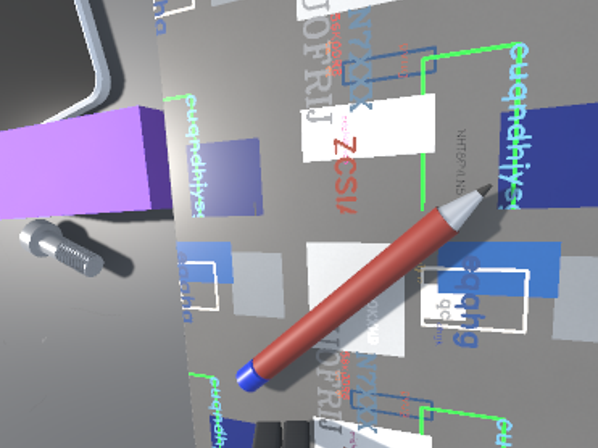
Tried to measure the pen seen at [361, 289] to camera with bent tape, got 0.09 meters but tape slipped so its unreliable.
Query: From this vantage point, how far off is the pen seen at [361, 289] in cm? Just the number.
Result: 11.4
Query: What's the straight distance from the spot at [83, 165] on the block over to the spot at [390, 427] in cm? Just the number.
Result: 15.3
